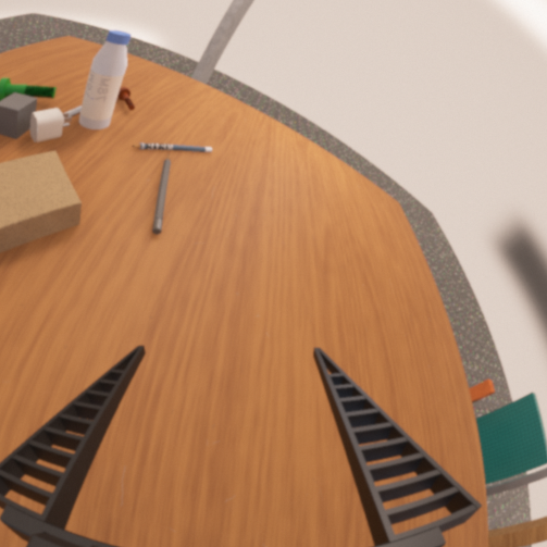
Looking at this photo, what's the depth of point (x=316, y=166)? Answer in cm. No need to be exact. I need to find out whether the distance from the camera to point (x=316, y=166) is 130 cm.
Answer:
The distance from the camera to point (x=316, y=166) is 62 cm.
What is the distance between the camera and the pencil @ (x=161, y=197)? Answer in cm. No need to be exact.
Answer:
Seen from the camera, the pencil @ (x=161, y=197) lies at a depth of 29 cm.
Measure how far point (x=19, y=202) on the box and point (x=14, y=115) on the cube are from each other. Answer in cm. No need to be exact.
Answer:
The vector from point (x=19, y=202) on the box to point (x=14, y=115) on the cube has a length of 15 cm.
